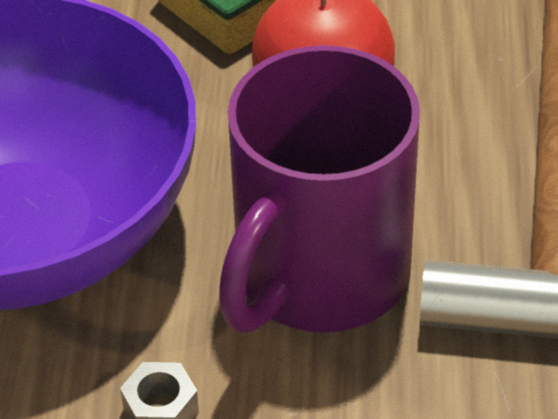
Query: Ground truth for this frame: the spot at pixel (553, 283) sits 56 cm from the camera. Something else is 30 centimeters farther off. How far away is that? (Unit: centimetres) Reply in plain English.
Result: It works out to 86 centimeters.
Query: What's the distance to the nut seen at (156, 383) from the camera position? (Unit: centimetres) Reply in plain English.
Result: The depth is 55.7 centimeters.
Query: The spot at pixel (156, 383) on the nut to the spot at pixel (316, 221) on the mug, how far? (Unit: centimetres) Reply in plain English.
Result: 7.8 centimeters
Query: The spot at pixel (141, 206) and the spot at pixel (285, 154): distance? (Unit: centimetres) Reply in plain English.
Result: It comes to 5.5 centimeters.
